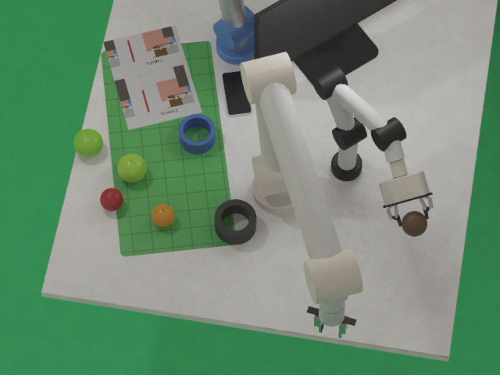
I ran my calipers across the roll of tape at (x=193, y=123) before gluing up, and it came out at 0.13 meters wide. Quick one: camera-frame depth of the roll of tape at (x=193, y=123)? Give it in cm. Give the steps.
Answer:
Physical size = 13.0 cm (from the question)
Opposite edges: (179, 134), (215, 134)
Apparent size = 215 - 179 = 36 px
Focal length ≈ 1950 px
Depth = focal length × physical size / apparent size = 1950 × 13.0 / 36 = 704.2 cm
